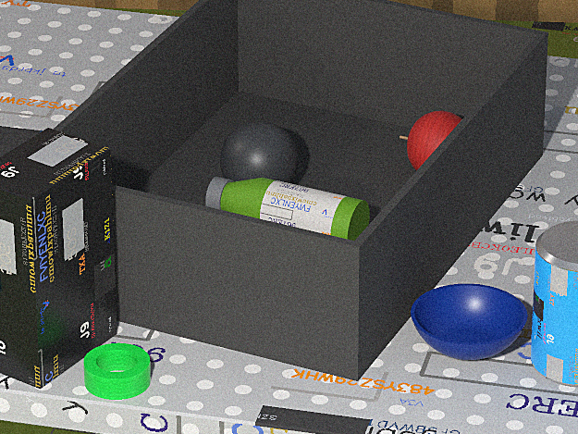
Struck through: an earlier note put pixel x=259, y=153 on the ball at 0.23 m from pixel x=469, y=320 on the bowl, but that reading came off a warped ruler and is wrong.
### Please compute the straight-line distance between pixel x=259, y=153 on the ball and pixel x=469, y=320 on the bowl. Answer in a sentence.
It's about 0.25 m.

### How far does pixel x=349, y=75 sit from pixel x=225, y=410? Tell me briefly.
approx 0.49 m

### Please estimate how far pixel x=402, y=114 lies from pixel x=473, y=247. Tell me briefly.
Straight line: 0.22 m.

